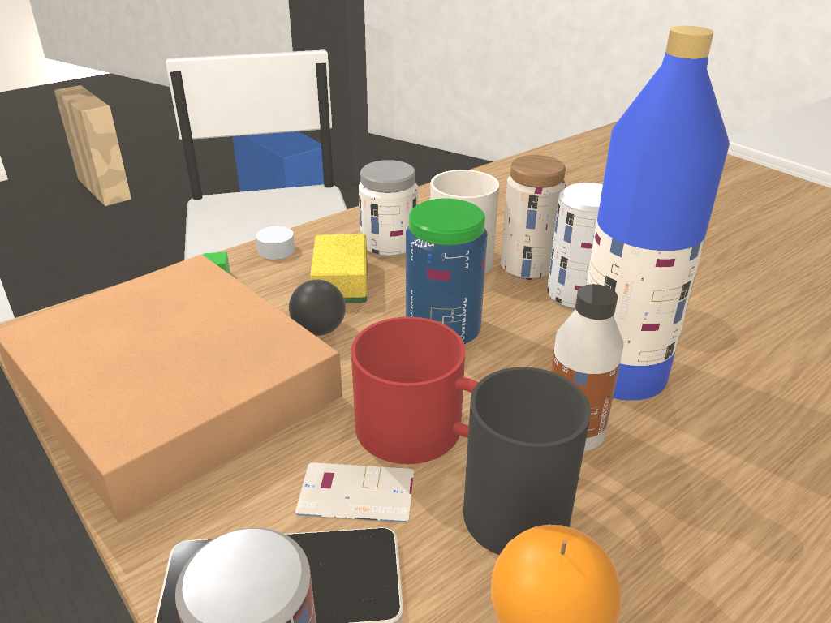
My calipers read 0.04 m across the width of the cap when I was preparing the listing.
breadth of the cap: 0.04 m
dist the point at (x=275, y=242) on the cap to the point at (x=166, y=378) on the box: 0.27 m
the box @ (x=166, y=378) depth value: 0.55 m
